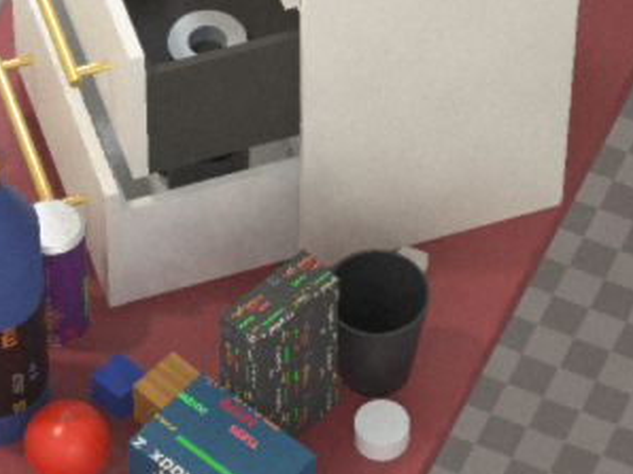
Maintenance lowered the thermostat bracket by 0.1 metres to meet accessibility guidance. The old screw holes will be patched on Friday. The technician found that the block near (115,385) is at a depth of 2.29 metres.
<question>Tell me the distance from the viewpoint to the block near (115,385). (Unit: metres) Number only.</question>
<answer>2.29</answer>
